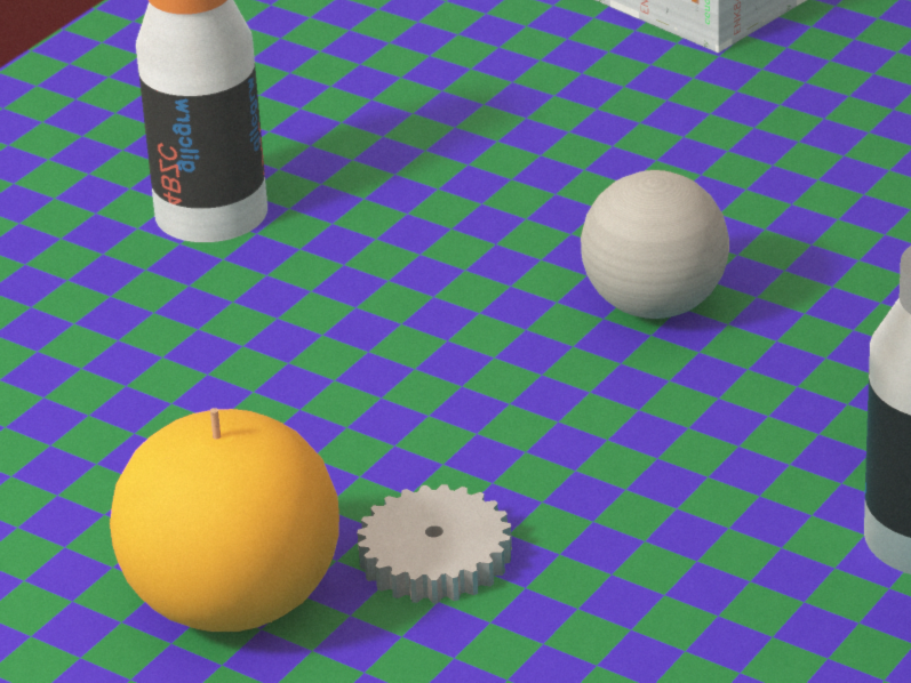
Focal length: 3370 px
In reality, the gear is 0.049 m wide.
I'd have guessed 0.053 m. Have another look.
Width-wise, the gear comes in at 0.049 m.
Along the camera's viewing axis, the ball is 1.175 m out.
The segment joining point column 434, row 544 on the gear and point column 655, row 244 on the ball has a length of 0.148 m.
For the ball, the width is 0.052 m.
